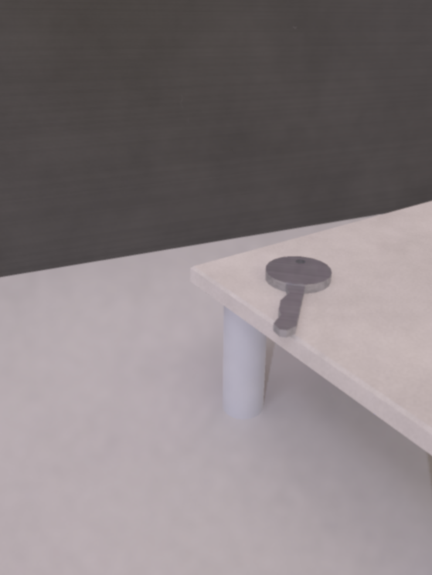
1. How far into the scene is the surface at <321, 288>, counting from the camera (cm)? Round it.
About 20 cm from the camera.
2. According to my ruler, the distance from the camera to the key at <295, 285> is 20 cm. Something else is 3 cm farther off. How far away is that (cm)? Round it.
Going by the figure you gave, it's 23 cm.
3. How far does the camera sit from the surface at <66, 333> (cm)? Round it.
It's 31 cm away.
